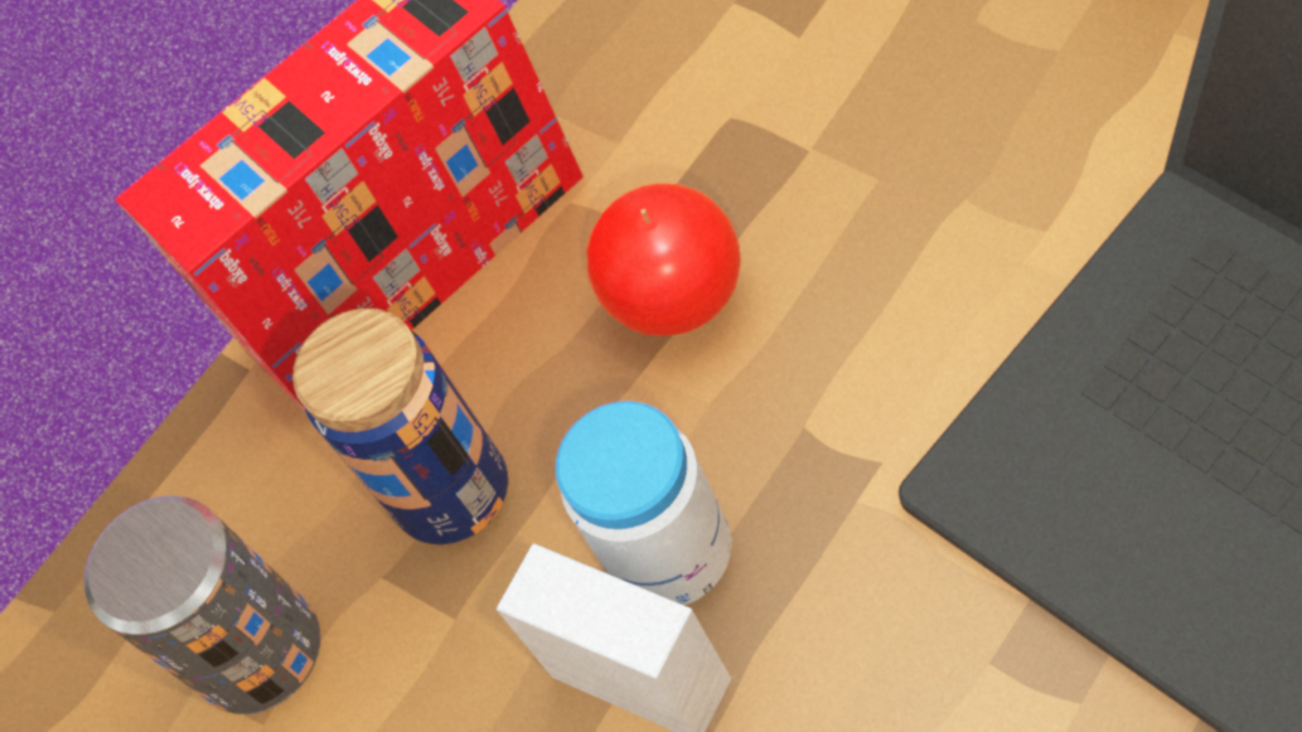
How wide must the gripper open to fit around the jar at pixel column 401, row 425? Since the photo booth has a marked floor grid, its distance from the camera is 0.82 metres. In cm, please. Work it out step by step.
Depth ≈ 82.0 cm (as stated)
Endpoints: (347, 464), (456, 389)
Span in pixels = √((456 − 347)² + (464 − 389)²) = 132 px
Focal length ≈ 1880 px
Real span = depth × span in pixels ÷ focal length = 82.0 × 132 ÷ 1880 = 5.8 cm
